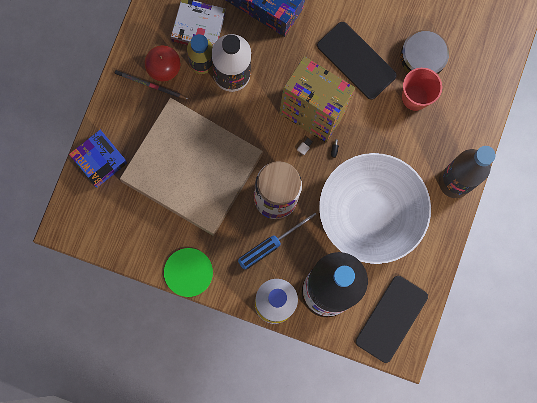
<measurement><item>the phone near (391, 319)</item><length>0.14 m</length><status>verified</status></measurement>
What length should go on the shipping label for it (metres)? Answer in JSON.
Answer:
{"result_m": 0.14}
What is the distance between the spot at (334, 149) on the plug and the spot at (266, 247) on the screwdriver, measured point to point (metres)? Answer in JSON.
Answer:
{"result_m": 0.21}
